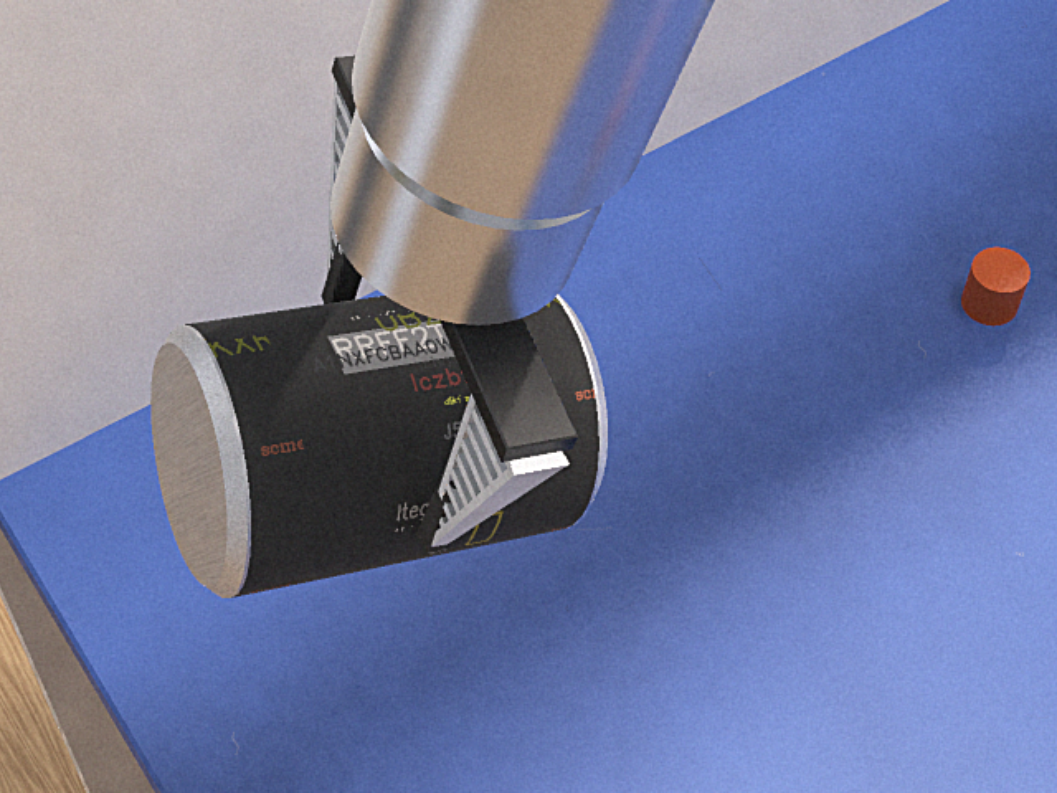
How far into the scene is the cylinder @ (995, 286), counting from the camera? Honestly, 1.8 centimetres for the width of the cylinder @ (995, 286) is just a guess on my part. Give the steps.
True size ≈ 2.7 cm
Edge pixels: (967, 277), (1022, 295)
Size in pixels = √((1022 − 967)² + (295 − 277)²) = 58 px
Focal length ≈ 1940 px
Depth = focal length × true size / size in pixels = 1940 × 2.7 / 58 = 90.3 cm
